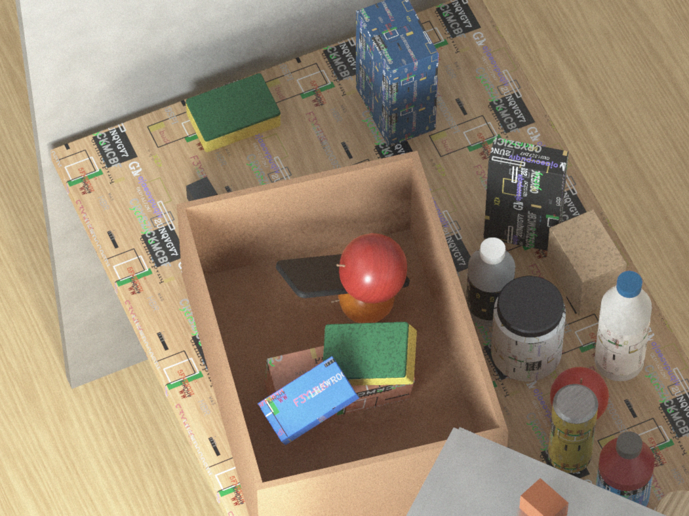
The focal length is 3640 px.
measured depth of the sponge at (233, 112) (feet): 15.1
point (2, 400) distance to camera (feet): 17
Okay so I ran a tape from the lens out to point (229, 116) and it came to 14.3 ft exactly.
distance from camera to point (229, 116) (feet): 14.3
